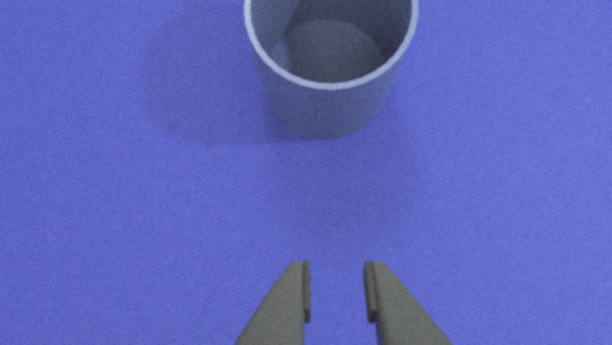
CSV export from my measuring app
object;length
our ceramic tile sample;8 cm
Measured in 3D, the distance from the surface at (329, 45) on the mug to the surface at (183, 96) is 11 cm.
